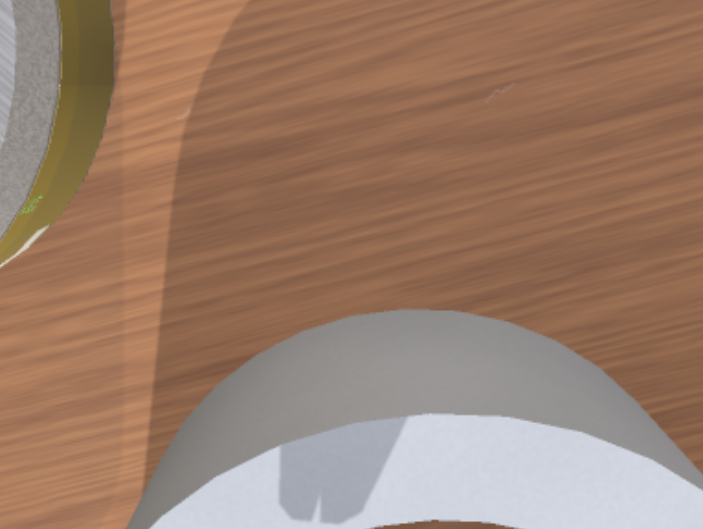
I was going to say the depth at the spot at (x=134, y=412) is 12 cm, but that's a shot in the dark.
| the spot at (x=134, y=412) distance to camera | 15.1 cm |
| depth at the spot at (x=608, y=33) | 13.9 cm |
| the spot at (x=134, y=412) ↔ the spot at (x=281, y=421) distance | 5.2 cm |
